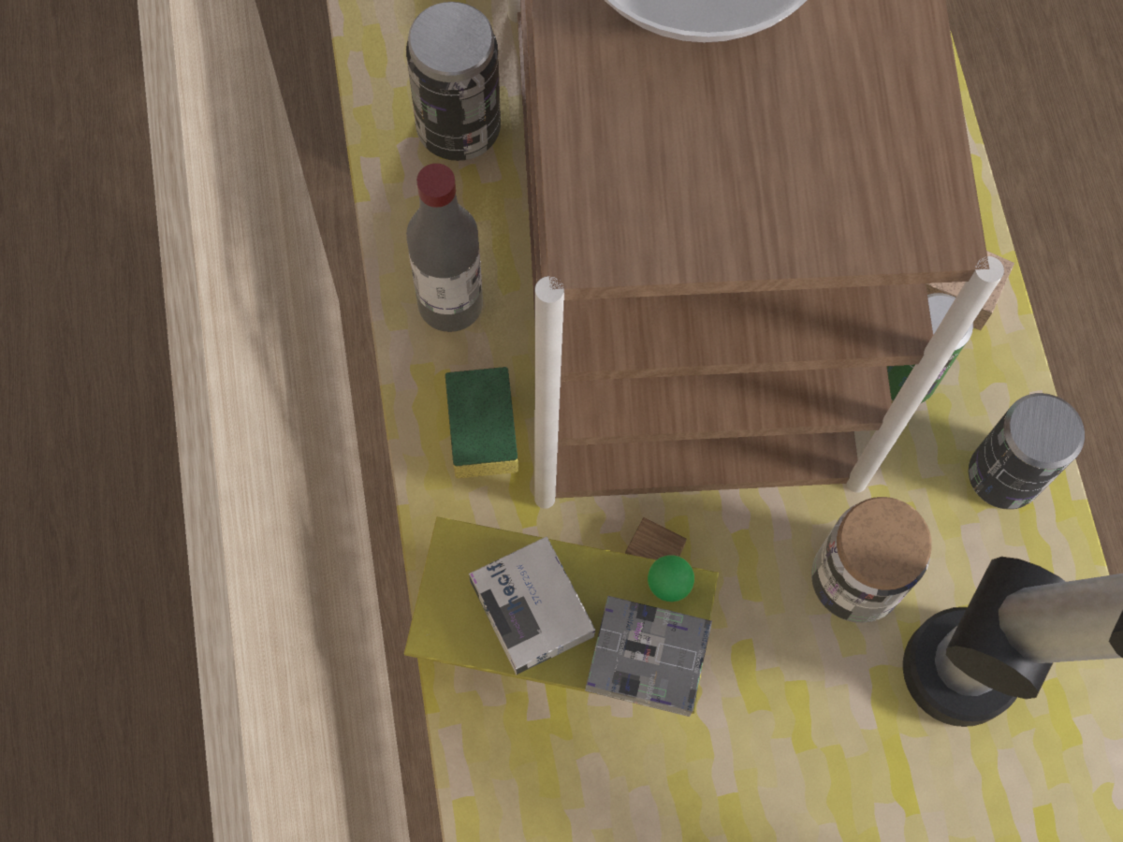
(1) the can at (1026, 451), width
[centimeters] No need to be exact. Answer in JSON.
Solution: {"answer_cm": 7}
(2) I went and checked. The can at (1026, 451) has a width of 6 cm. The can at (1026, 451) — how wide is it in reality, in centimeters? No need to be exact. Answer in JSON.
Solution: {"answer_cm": 6}
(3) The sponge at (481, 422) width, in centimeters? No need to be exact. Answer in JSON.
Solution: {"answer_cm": 5}
